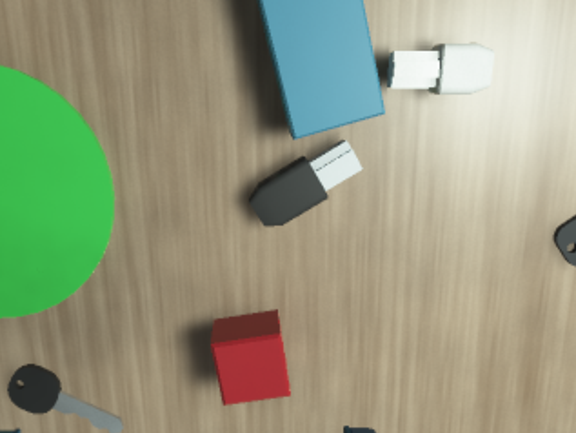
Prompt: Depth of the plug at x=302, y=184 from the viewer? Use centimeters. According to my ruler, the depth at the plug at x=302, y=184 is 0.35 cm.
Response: 0.35 cm can't be right. It looks like about 22 cm.

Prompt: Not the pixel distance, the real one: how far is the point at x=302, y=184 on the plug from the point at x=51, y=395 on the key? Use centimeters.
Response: 13.6 cm

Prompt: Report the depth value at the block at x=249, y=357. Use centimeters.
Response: 21.8 cm

